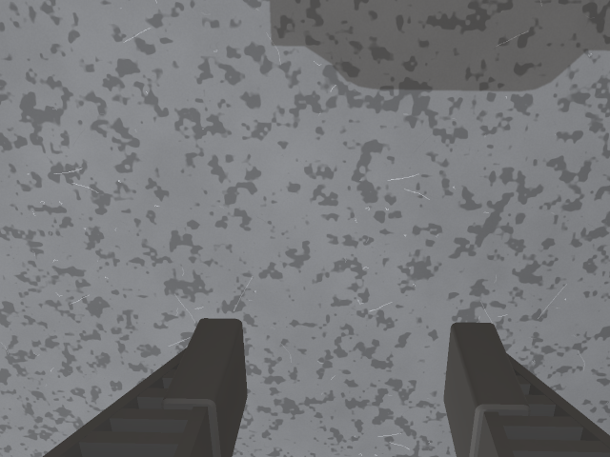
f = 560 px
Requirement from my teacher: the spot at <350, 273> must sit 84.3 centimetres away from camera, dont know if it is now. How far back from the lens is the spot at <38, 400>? Around 34.2 centimetres.
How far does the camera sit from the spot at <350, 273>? It's about 28.7 centimetres away.
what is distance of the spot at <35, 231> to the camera Roughly 29.4 centimetres.
